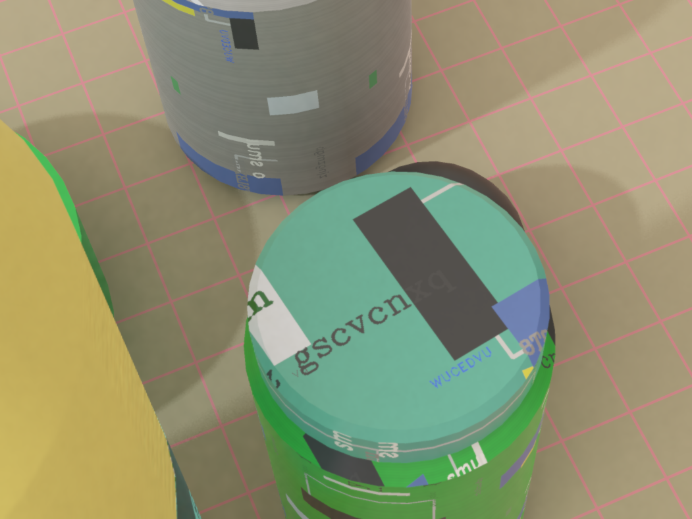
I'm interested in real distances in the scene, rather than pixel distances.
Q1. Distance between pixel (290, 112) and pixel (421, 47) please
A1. About 8.8cm.

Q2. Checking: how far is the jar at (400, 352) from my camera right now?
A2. Looks like 28.4cm.

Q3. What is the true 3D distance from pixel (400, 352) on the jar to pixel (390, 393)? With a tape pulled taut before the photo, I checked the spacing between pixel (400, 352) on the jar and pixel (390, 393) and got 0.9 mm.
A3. That 0.9 mm doesn't fit this picture. I'd estimate 0.9cm.

